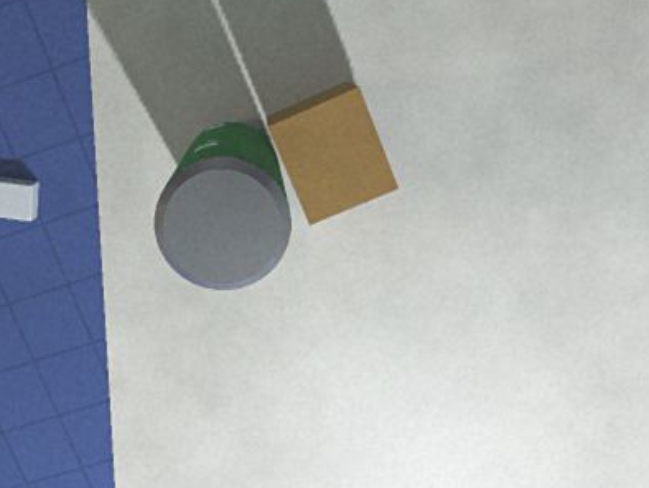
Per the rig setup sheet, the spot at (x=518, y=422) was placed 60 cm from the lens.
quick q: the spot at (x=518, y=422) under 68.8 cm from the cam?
Yes
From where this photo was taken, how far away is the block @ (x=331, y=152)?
45.3 cm
